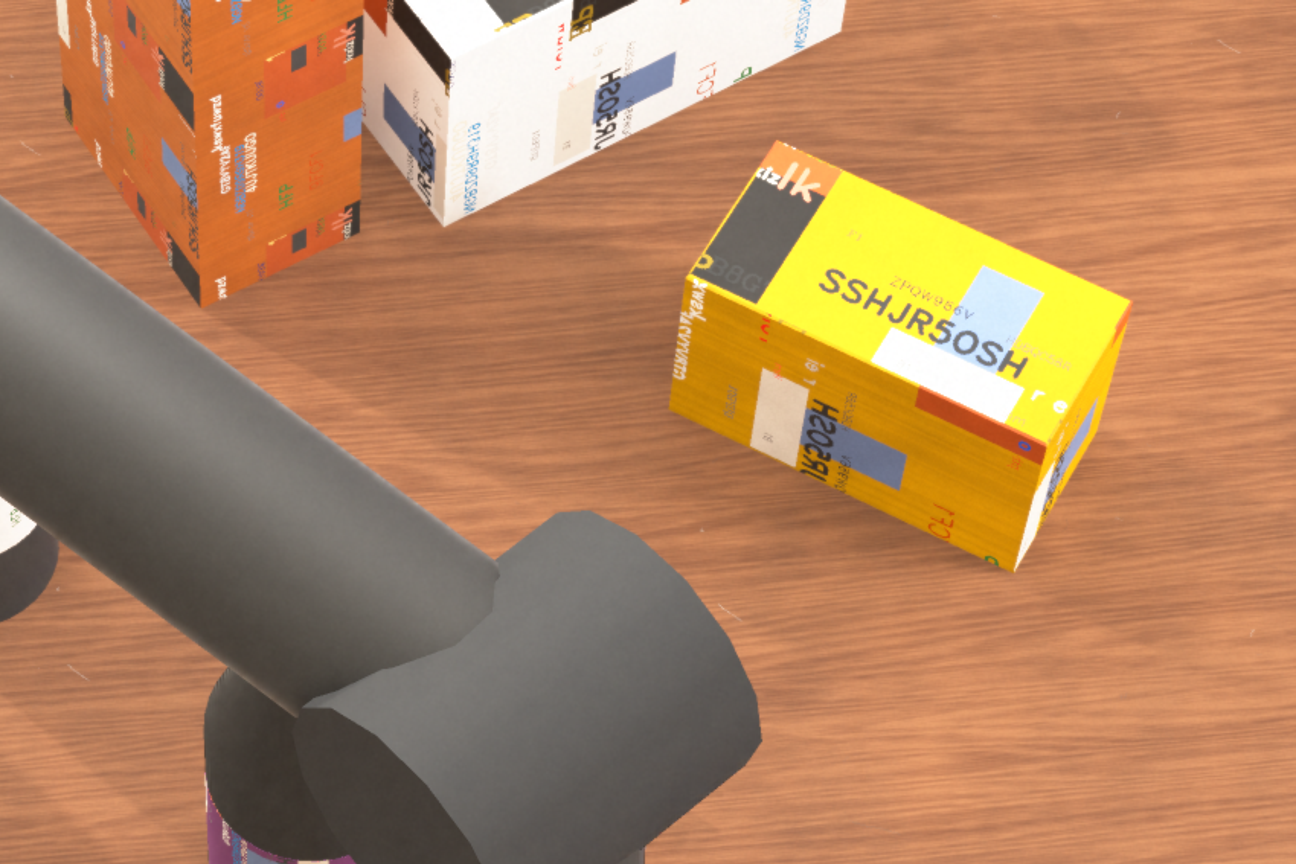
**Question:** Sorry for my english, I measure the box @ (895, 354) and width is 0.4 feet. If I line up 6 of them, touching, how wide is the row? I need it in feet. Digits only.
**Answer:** 2.4

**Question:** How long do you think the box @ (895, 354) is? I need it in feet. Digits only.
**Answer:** 0.6

